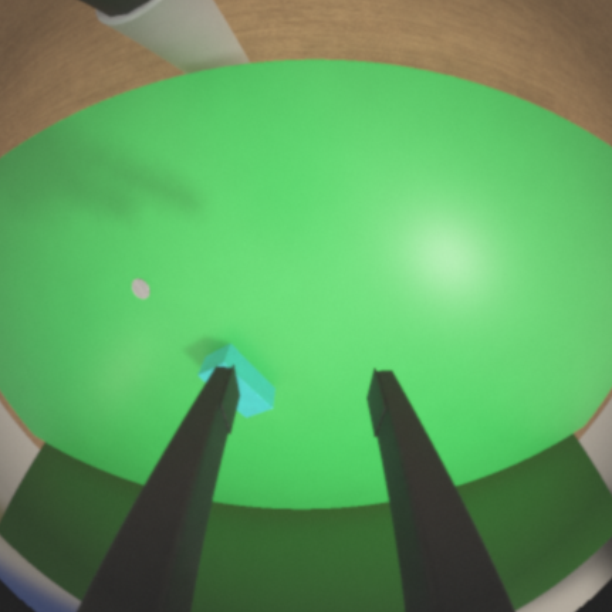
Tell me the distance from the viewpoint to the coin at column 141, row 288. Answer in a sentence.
That's 215 mm.
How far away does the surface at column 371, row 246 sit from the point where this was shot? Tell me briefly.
Roughly 199 mm.
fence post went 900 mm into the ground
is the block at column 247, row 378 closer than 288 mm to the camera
yes
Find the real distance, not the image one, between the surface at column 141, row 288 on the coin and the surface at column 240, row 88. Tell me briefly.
~189 mm
